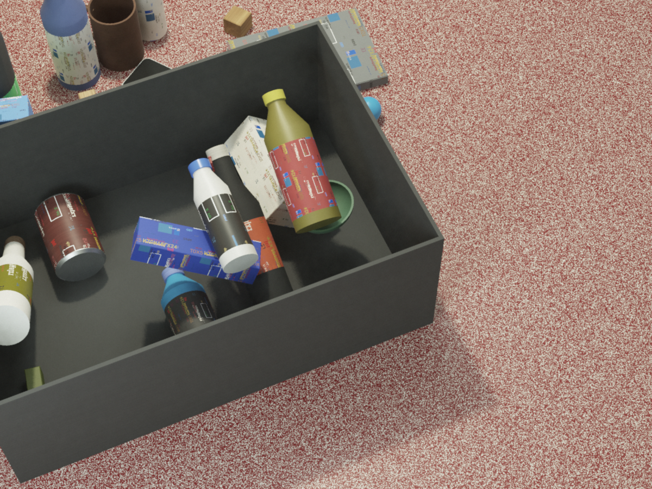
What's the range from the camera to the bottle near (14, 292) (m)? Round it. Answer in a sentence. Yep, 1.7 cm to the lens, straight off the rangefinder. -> I think there's been a mix-up: it looks like 1.7 m, not 1.7 cm.
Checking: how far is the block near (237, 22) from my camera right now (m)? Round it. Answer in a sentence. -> I'd say 2.1 m.
